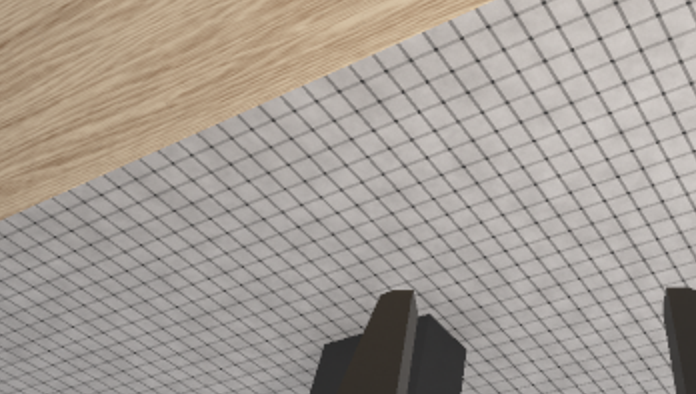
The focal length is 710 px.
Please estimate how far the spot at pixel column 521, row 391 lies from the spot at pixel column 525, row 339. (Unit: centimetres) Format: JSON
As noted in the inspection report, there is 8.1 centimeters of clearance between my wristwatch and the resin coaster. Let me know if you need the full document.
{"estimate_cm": 26}

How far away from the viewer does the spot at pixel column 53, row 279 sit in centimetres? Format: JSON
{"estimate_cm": 202.2}

